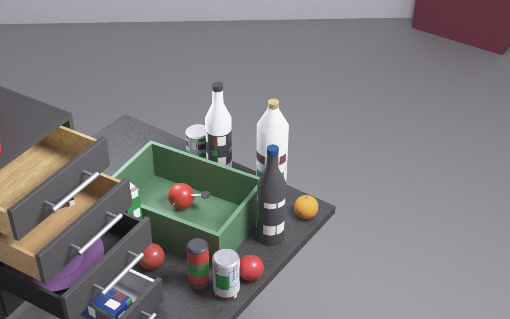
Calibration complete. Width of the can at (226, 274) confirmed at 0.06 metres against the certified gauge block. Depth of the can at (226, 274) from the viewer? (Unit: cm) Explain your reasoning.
True size = 6.0 cm (your figure)
Endpoints: (213, 274), (239, 274)
Size in the image = 239 - 213 = 26 px
Focal length ≈ 770 px
Depth = focal length · true size / size in the image = 770 · 6.0 / 26 = 177.7 cm
